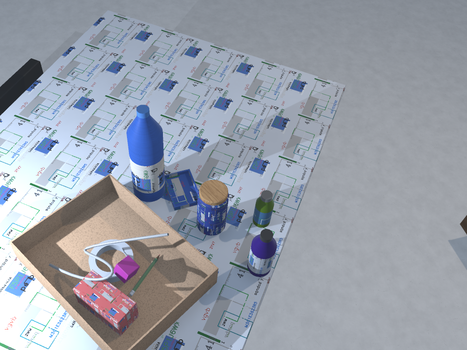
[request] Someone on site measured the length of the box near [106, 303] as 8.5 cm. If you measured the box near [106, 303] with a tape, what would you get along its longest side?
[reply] 8.5 cm
